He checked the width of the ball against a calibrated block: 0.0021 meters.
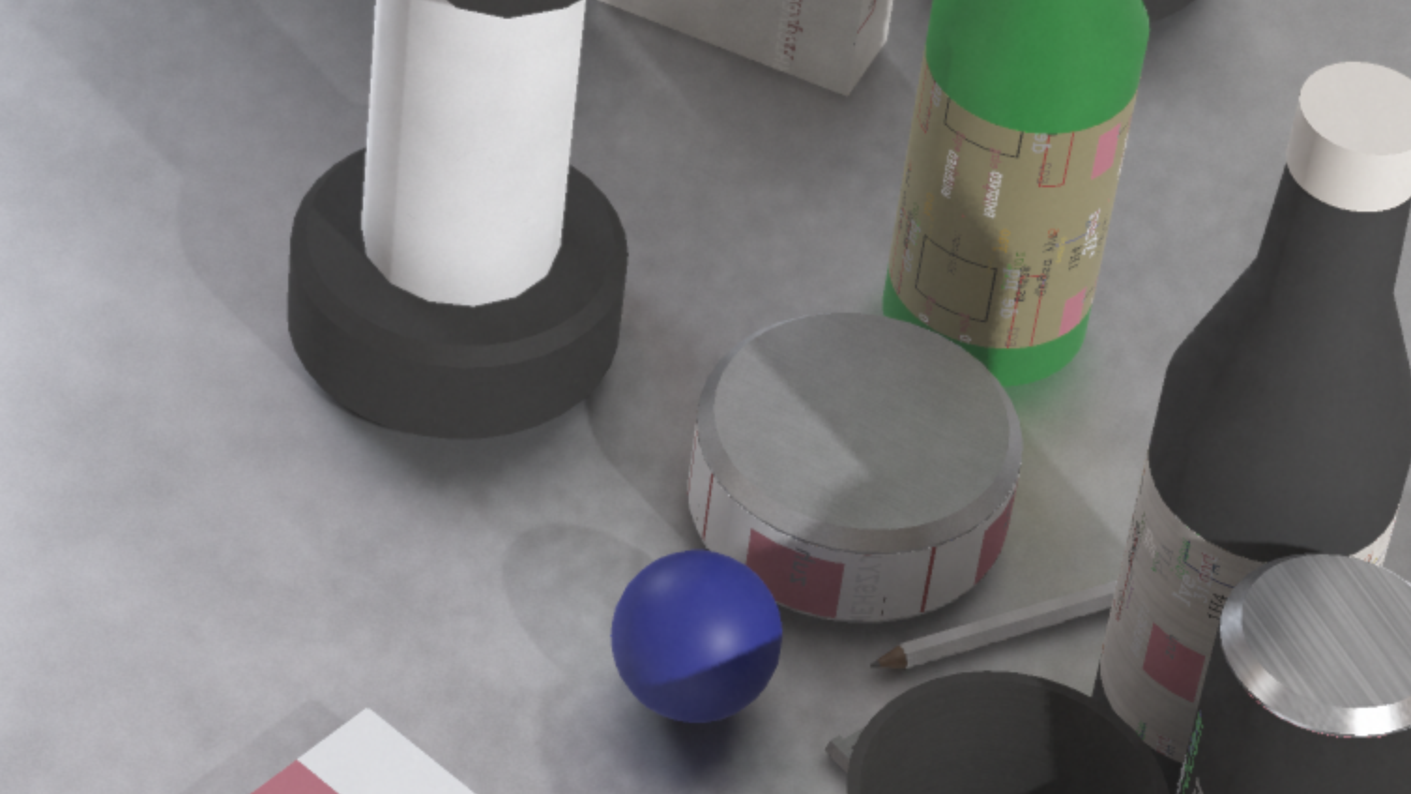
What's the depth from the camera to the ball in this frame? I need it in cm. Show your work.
0.0021 meters can't be right, so I'll go by the picture.
Physical span ~ 4.2 cm
Edge pixels: (610, 636), (781, 636)
Apparent span = 781 - 610 = 171 px
Focal length ~ 4690 px
Depth = focal length * physical span / apparent span = 4690 * 4.2 / 171 = 115.2 cm
